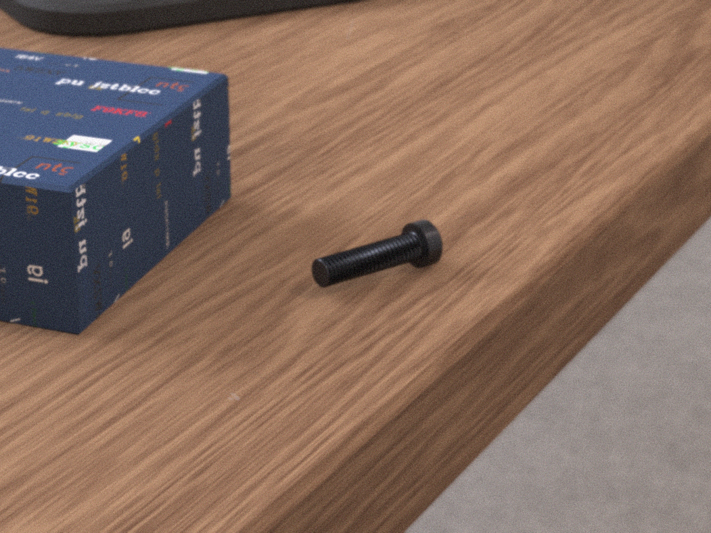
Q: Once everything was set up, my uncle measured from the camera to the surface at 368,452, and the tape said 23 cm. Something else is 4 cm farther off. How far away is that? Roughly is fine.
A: 27 cm
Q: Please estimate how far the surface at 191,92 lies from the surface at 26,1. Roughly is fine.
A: 14 cm
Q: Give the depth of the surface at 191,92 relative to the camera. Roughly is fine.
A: 28 cm
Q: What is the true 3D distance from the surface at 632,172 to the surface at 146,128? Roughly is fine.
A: 10 cm
